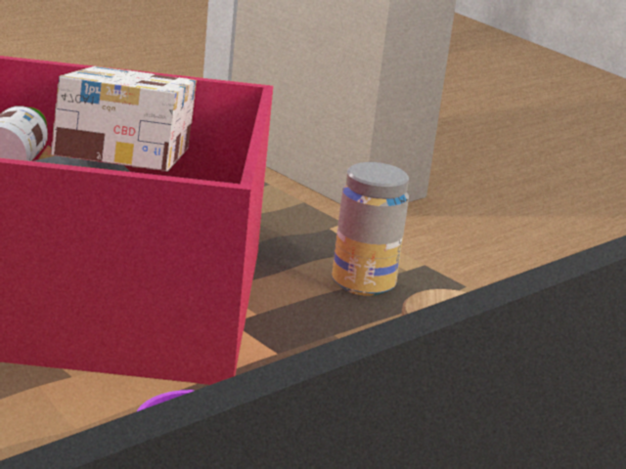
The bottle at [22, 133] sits 103.9 cm from the camera.
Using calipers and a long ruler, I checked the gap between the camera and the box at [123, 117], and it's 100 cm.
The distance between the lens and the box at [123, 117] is 100 cm.
